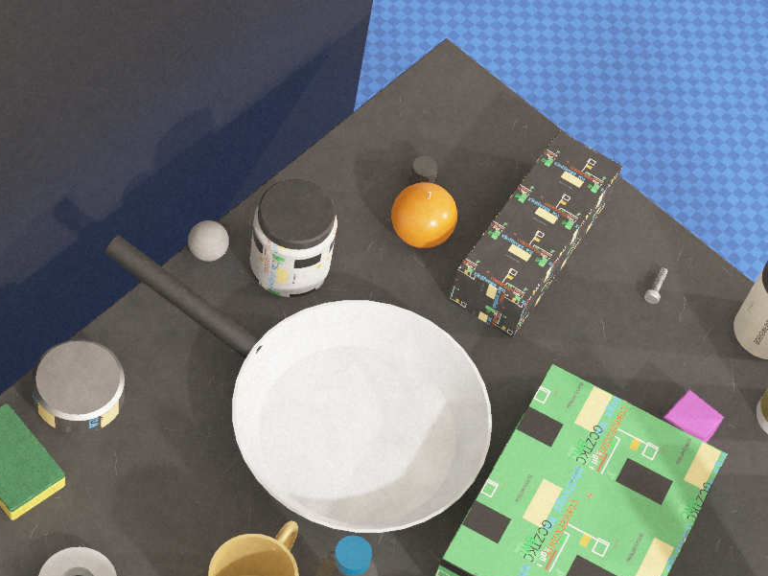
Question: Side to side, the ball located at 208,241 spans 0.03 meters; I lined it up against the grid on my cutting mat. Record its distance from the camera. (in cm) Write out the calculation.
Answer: Physical size = 3.0 cm (from the question)
Opposite edges: (190, 249), (225, 232)
Size in the image = √((225 − 190)² + (249 − 232)²) = 39 px
Focal length ≈ 1810 px
Depth = focal length × physical size ÷ size in the image = 1810 × 3.0 ÷ 39 = 139.2 cm
